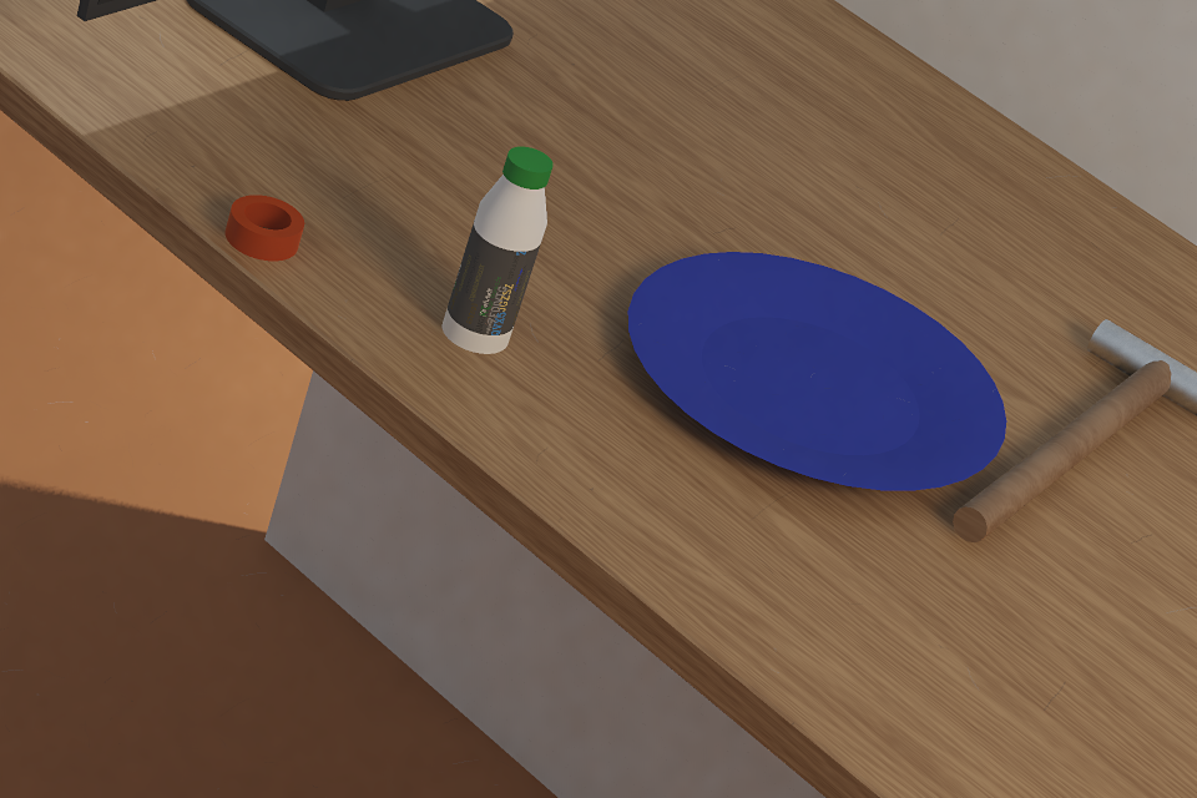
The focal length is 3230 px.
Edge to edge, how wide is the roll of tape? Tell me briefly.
5 cm, roughly.

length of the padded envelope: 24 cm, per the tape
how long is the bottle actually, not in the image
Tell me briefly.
Around 14 cm, longest side.

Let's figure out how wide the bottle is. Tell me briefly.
It measures about 4 cm.

